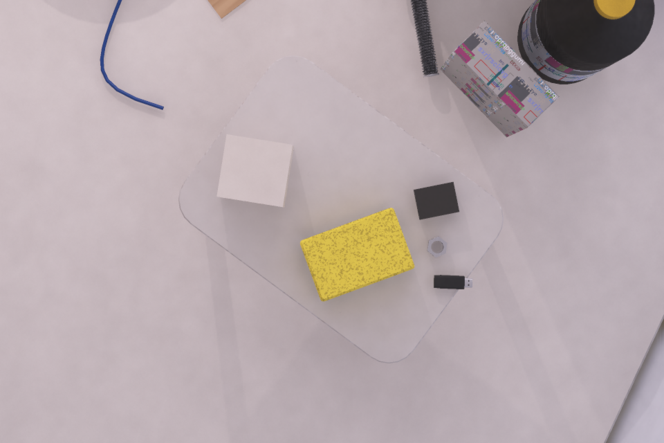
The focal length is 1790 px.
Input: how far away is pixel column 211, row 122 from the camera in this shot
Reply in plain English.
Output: The z-distance from the camera to pixel column 211, row 122 is 1.69 metres.
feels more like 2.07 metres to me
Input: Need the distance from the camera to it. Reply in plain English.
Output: Seen from the camera, pixel column 211, row 122 lies at a depth of 1.69 metres.
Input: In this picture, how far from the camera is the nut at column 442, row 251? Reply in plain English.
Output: The depth at the nut at column 442, row 251 is 1.56 metres.
